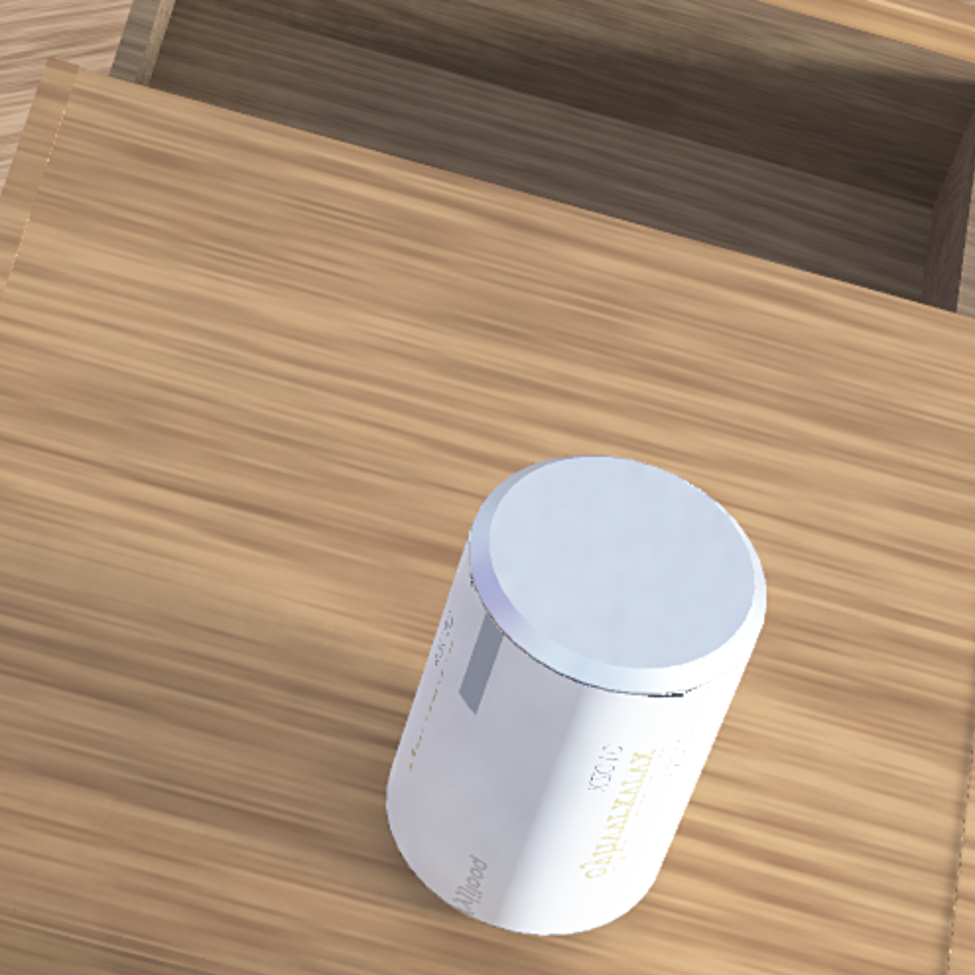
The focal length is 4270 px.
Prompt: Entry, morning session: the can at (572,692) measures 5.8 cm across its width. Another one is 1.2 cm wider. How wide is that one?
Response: That would be 7 cm.

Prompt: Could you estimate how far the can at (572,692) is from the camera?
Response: It's 81.8 cm away.

